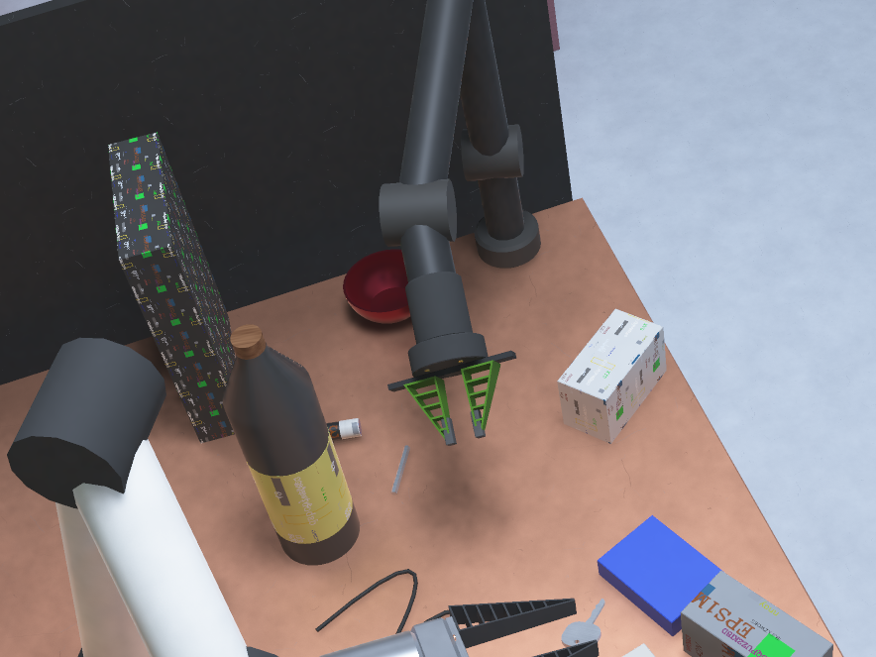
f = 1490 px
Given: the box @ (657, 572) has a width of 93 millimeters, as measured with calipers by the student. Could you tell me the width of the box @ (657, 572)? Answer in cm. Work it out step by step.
True size ~ 9.3 cm (as stated)
So the width is 9.3 cm.
